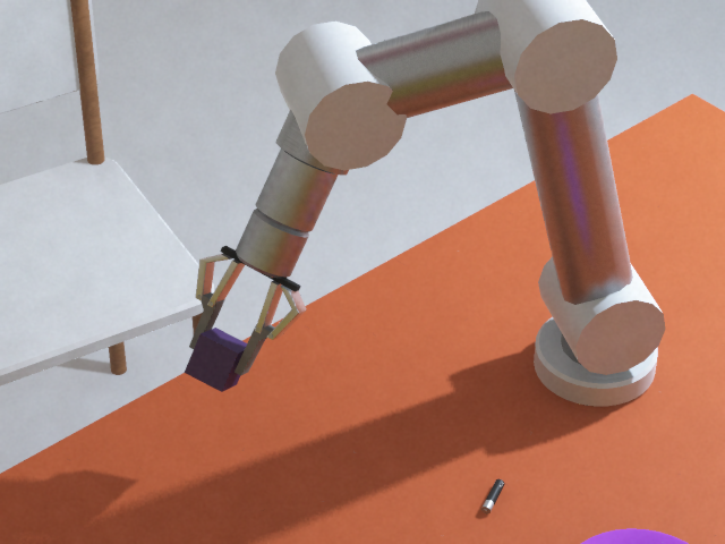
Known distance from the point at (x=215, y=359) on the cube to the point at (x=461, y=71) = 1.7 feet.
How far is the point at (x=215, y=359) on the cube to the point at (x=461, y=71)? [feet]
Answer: 1.7 feet
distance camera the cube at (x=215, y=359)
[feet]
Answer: 8.3 feet
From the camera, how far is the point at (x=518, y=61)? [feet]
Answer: 7.6 feet
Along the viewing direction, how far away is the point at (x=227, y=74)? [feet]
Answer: 17.3 feet
